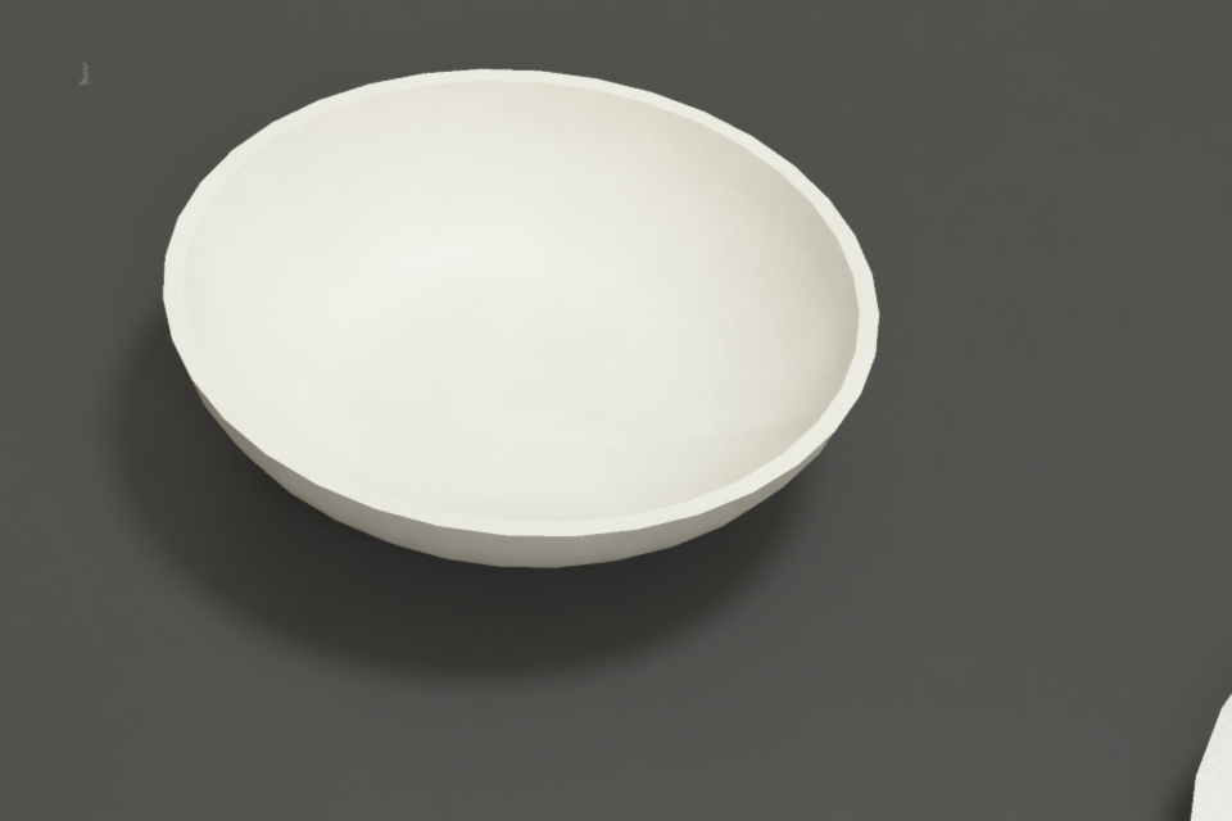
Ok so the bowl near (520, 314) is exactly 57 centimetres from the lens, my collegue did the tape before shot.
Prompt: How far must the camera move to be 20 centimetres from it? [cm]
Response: 37

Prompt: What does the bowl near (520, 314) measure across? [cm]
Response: 10.7

